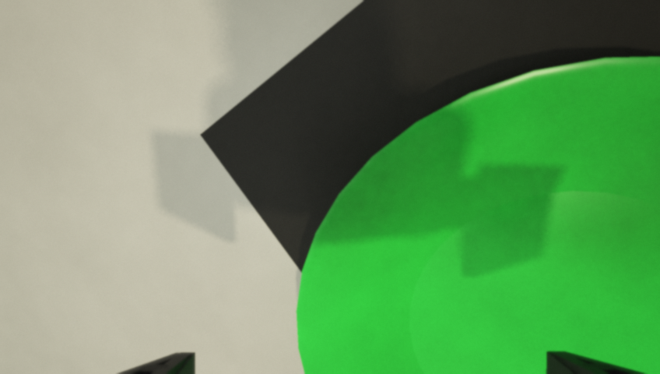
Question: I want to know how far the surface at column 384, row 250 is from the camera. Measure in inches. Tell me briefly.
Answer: I'd say 6.1 inches.

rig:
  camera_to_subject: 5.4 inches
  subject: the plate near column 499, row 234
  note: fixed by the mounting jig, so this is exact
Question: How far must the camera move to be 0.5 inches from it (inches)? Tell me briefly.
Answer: That comes to 4.9 inches.

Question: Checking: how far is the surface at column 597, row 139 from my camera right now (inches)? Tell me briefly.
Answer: It's 4.5 inches away.

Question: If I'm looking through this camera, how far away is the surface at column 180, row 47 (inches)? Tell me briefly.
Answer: 5.8 inches from the camera.

